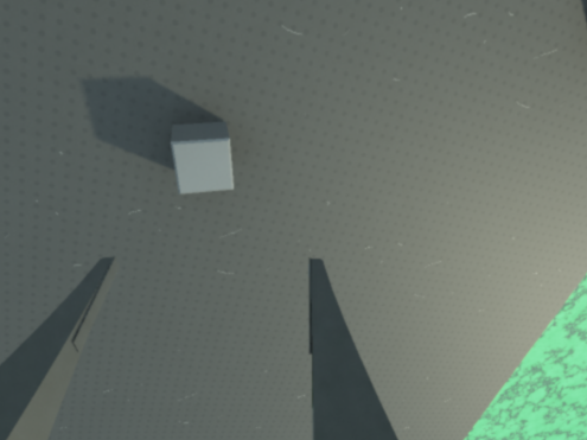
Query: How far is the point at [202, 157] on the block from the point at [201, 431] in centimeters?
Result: 30.8 cm
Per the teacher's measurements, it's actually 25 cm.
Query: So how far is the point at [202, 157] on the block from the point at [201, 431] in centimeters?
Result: 25 cm
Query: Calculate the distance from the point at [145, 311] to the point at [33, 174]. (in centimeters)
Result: 10.6 cm
